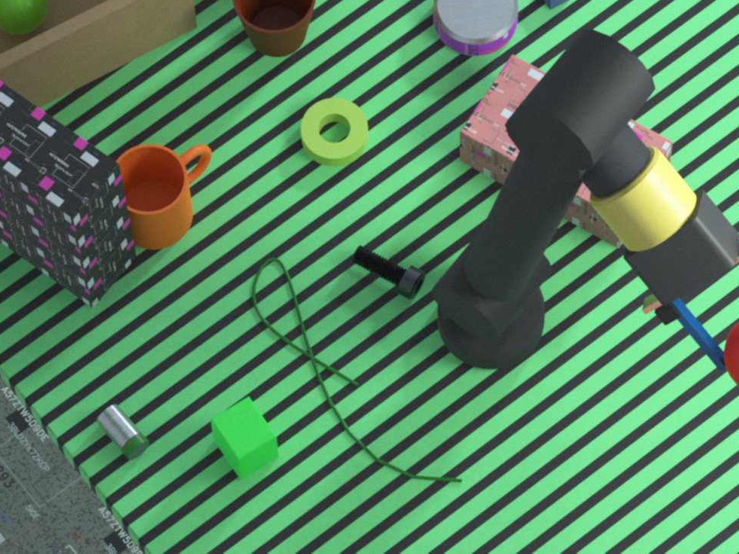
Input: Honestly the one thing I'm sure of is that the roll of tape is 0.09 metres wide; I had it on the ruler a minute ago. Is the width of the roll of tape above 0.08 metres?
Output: yes
